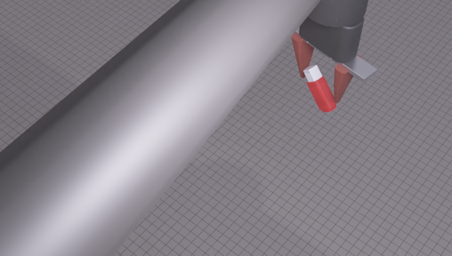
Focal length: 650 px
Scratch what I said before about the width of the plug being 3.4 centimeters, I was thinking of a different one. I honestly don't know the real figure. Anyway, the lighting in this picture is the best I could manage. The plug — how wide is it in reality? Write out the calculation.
Distance ≈ 75.3 cm
Edge pixels: (311, 93), (328, 84)
Size in the image = √((328 − 311)² + (93 − 84)²) = 19 px
Real size = distance × size in the image ÷ focal length = 75.3 × 19 ÷ 650 = 2.2 cm
